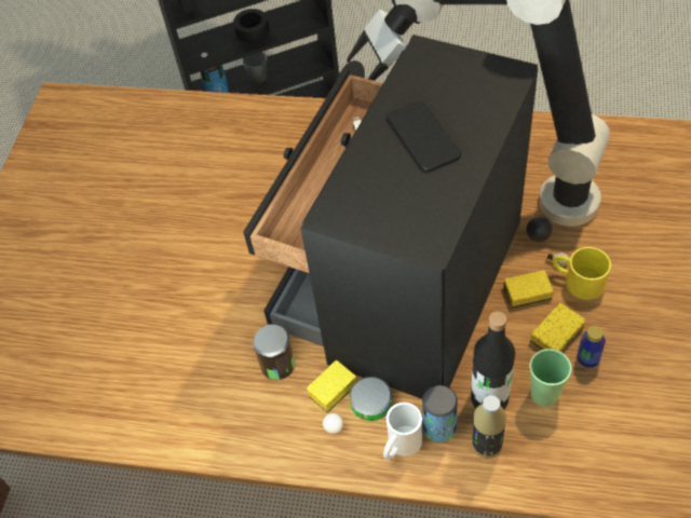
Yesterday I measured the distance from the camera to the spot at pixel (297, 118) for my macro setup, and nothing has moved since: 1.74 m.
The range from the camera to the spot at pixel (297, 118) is 1.74 m.
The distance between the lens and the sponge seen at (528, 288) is 1.46 m.
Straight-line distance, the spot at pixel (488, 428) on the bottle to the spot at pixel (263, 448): 0.33 m.
